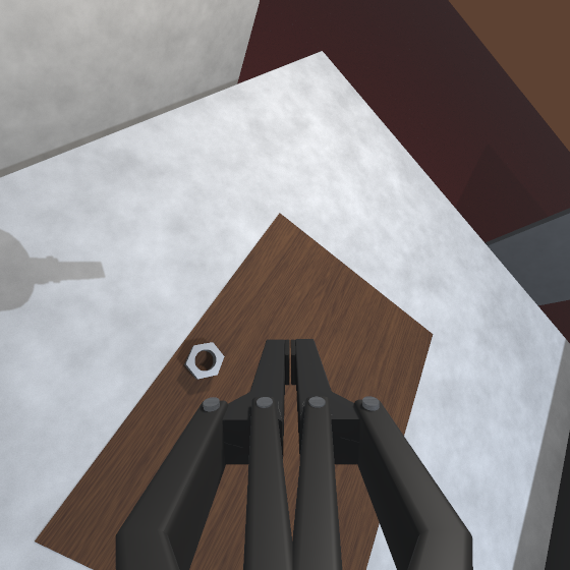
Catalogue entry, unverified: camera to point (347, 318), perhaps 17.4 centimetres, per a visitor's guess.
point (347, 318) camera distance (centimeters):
45.8
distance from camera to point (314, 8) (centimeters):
208.3
